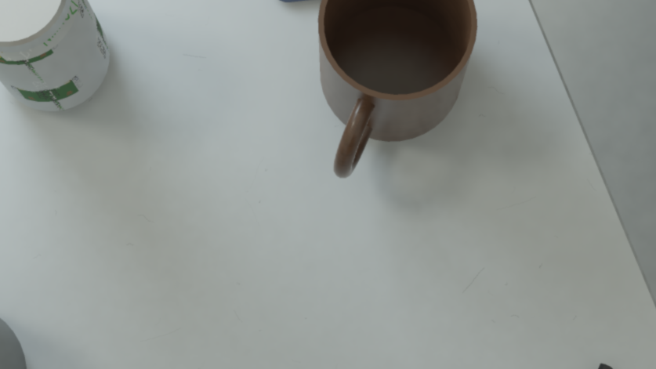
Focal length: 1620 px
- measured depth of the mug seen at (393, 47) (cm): 93.5
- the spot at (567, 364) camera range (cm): 90.6
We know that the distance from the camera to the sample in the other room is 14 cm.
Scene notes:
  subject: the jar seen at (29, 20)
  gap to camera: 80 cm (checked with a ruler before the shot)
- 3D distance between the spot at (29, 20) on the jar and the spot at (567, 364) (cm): 35.2
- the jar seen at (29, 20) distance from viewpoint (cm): 80
